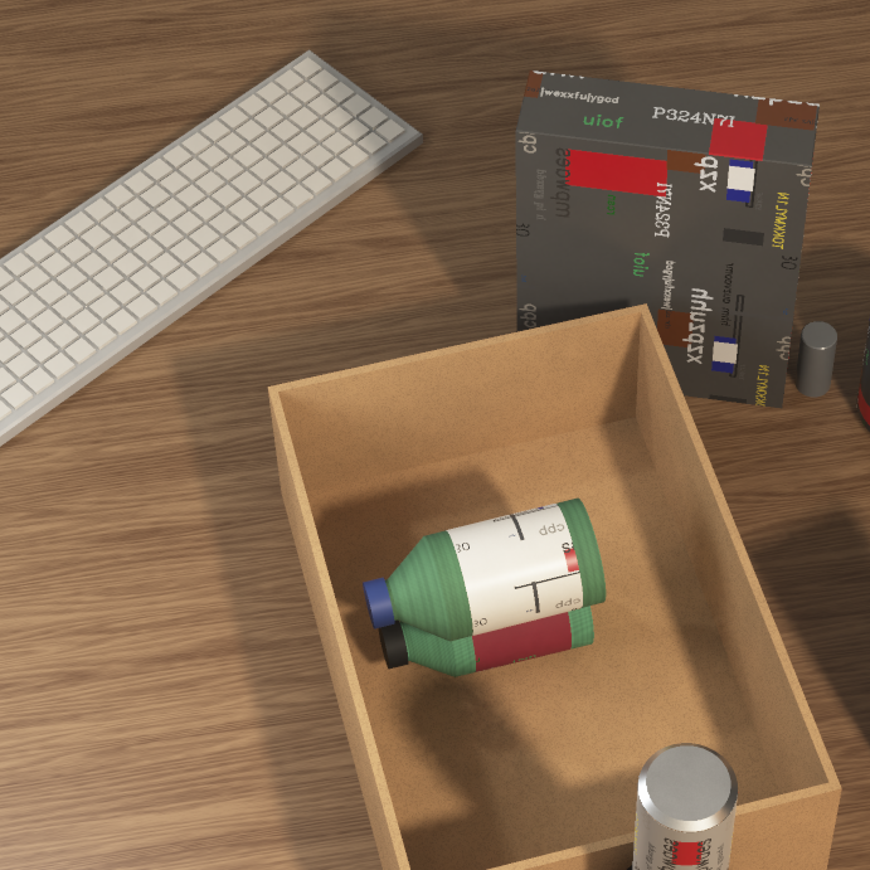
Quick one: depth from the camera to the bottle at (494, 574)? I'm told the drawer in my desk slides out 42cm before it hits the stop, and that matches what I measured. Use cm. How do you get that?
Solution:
Actual size ≈ 6.6 cm
Edges: (469, 524), (495, 628)
Size in pixels = √((495 − 469)² + (628 − 524)²) = 107 px
Focal length ≈ 2590 px
Depth = focal length × actual size / size in pixels = 2590 × 6.6 / 107 = 159.8 cm
